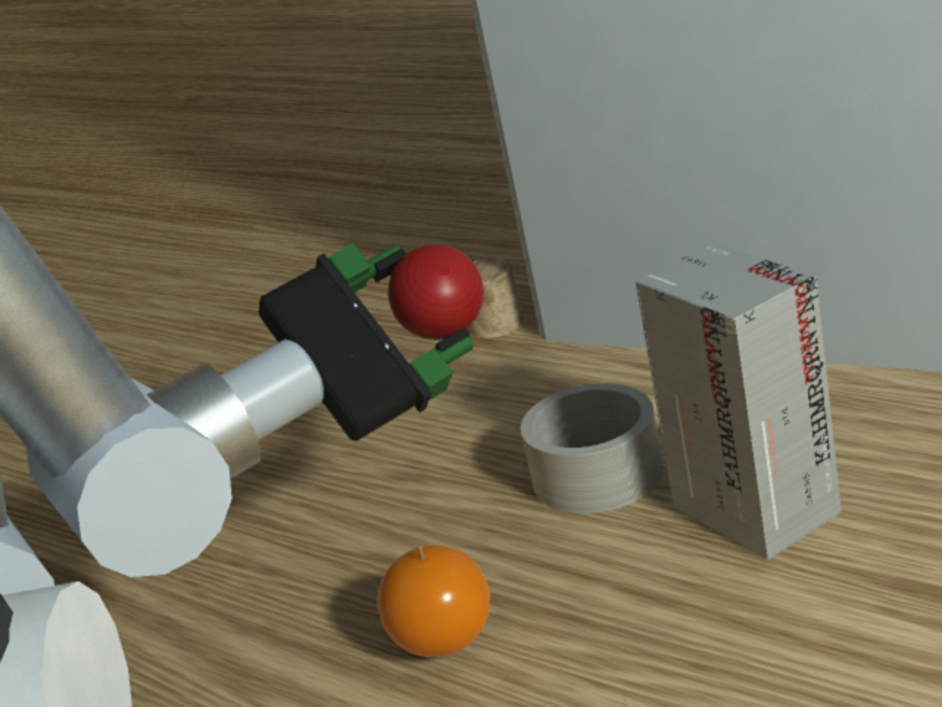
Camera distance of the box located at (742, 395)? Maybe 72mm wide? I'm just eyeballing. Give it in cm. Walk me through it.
Real size ≈ 11.0 cm
Edge pixels: (657, 414), (827, 385)
Size in the image = √((827 - 657)² + (414 - 385)²) = 172 px
Focal length ≈ 1440 px
Depth = focal length · real size / size in the image = 1440 · 11.0 / 172 = 92.1 cm
